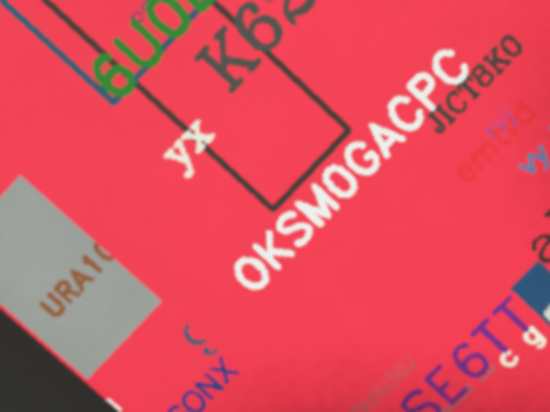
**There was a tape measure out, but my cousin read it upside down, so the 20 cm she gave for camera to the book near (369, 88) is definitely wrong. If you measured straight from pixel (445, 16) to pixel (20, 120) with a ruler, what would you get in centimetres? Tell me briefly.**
7.2 cm or so.

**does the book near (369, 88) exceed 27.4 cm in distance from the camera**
no

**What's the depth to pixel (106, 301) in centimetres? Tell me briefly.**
Somewhere near 18.4 cm.

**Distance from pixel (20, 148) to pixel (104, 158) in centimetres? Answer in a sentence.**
I'd say 1.4 cm.

